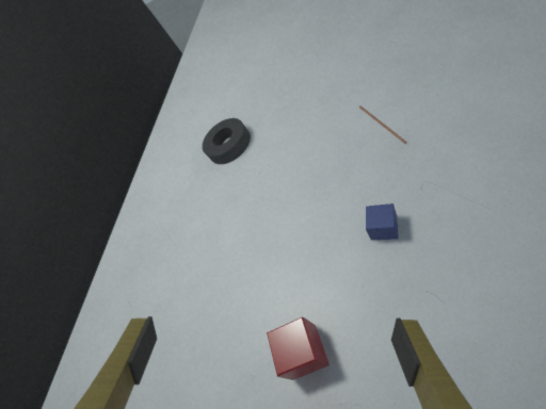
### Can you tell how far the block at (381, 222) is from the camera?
267 millimetres

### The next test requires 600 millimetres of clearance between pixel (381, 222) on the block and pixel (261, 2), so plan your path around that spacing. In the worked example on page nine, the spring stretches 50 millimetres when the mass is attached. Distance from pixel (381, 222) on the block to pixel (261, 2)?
586 millimetres

